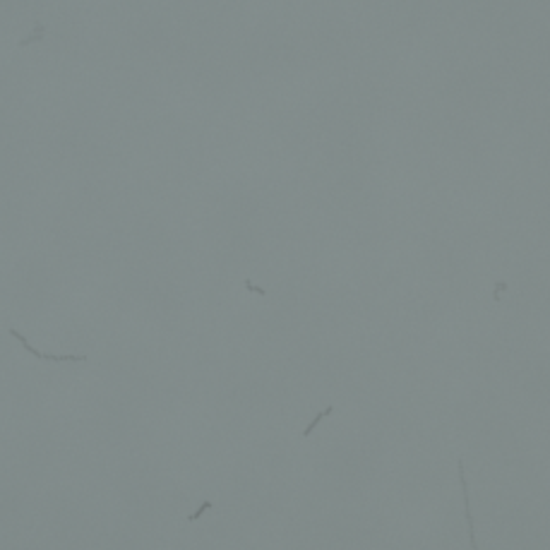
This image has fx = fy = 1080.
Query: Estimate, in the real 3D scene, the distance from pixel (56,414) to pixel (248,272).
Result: 0.021 meters
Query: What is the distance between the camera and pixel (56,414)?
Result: 0.096 meters
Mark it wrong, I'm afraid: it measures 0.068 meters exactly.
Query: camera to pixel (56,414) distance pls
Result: 0.068 meters
